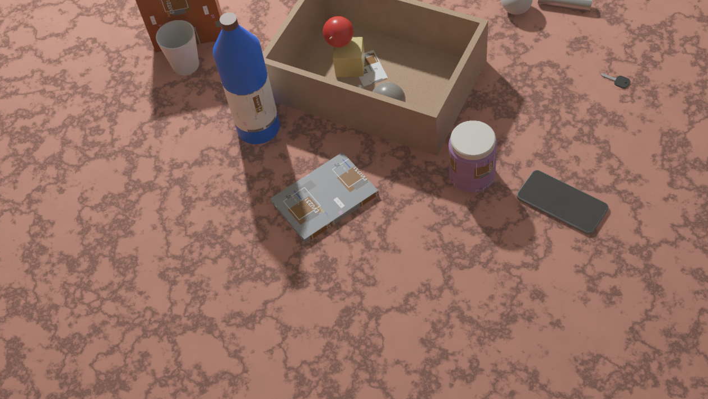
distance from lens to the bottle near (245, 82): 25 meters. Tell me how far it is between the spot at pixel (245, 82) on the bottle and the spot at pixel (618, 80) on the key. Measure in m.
0.74 meters
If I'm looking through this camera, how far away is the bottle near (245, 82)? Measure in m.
That 25 meters doesn't fit this picture. I'd estimate 1.73 meters.
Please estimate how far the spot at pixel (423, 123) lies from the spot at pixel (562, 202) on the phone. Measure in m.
0.29 meters
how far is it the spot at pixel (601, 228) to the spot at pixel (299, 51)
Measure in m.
0.72 meters
